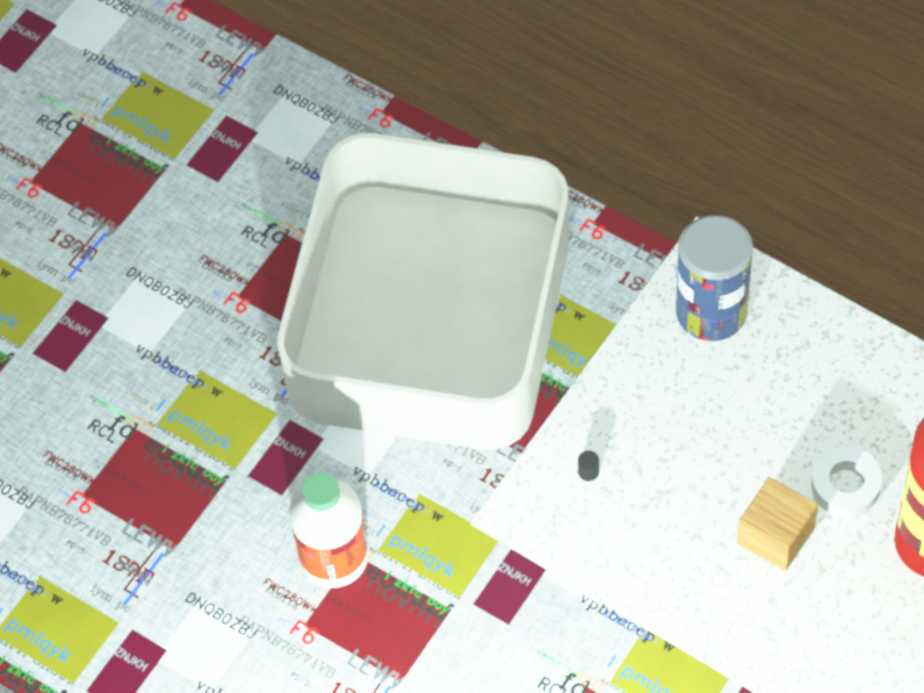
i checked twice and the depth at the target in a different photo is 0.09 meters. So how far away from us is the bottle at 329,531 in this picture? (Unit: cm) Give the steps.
Actual size: about 5.9 cm
Opposite edges: (293, 536), (363, 523)
Size in pixels = sqrt((363 - 293)^2 + (536 - 523)^2) = 71 px
Focal length: about 2890 px
Depth = focal length * actual size / size in pixels = 2890 * 5.9 / 71 = 240.2 cm
